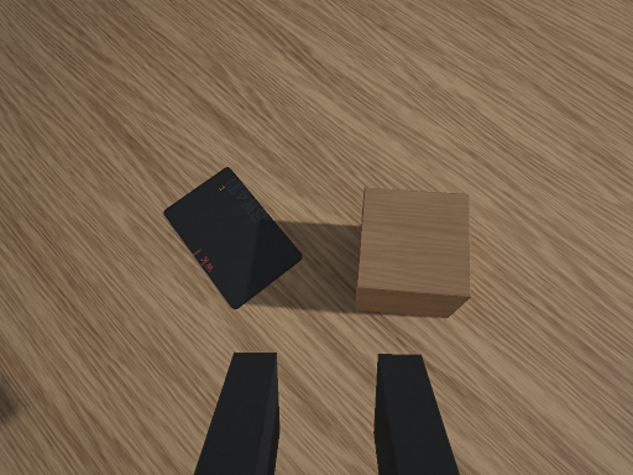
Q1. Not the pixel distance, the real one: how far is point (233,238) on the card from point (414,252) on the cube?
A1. 123 millimetres

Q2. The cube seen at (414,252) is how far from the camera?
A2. 221 millimetres

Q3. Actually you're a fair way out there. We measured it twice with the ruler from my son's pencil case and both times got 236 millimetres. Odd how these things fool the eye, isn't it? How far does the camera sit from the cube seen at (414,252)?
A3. 236 millimetres

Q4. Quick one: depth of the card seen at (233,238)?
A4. 308 millimetres

